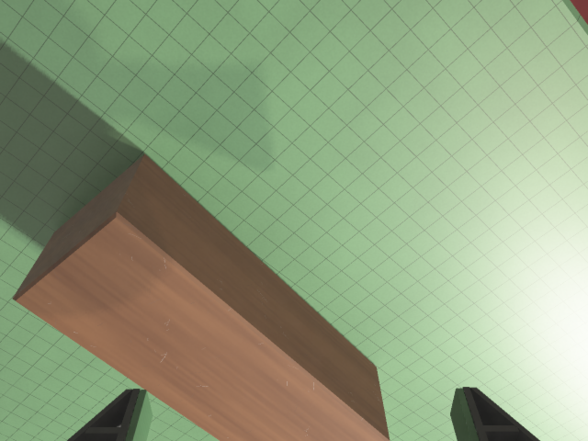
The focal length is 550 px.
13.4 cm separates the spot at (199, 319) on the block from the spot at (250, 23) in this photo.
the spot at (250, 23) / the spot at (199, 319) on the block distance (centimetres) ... 13.4
